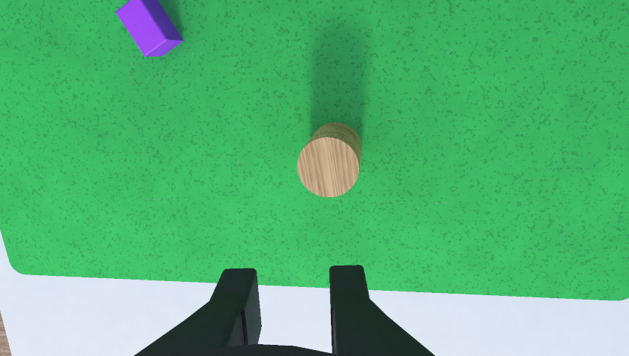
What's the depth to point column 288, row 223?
13.7 inches
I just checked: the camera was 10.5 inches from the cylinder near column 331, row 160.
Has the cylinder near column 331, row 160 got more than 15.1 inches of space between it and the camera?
nope
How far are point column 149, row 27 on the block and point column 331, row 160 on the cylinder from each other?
6.4 inches
